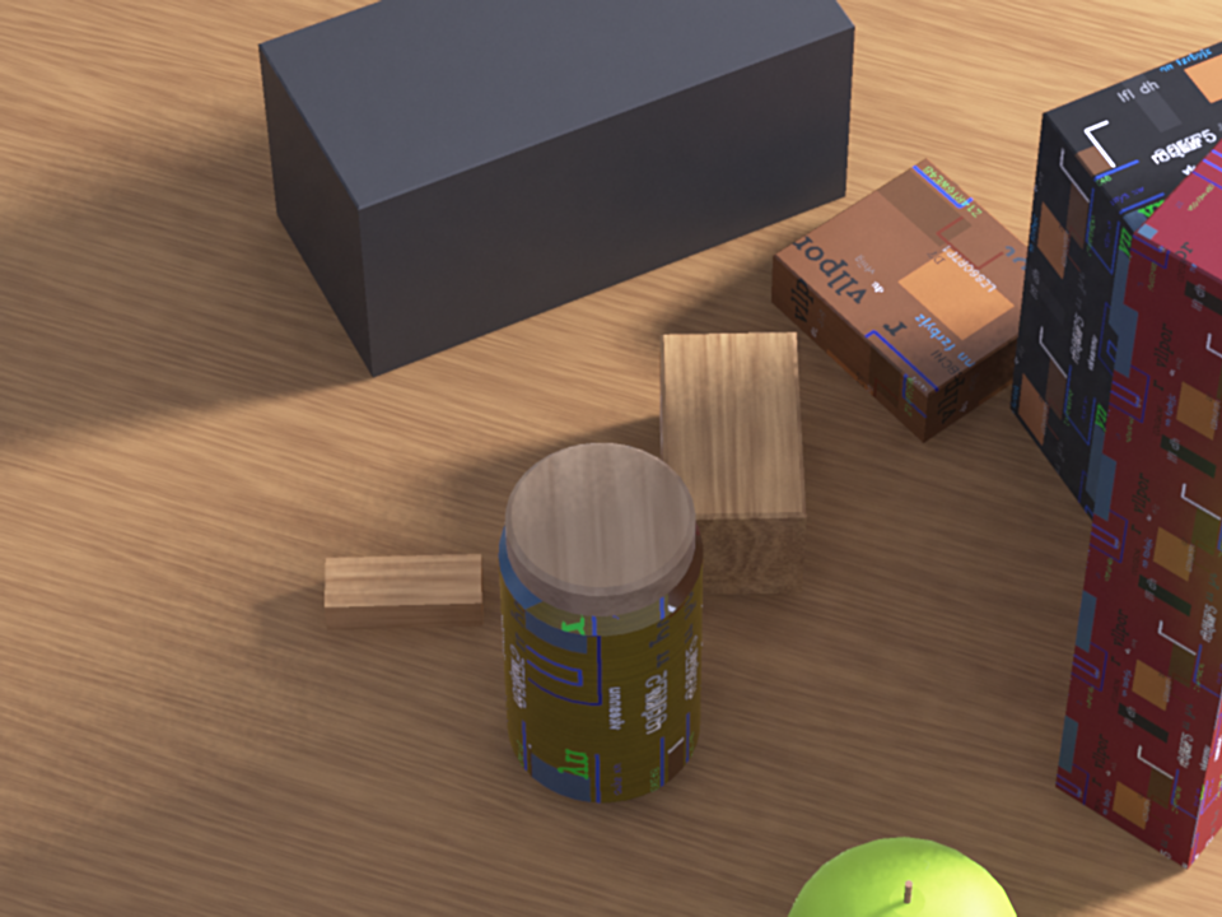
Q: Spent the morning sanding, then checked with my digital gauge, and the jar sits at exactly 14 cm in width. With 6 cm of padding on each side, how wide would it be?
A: 26 cm
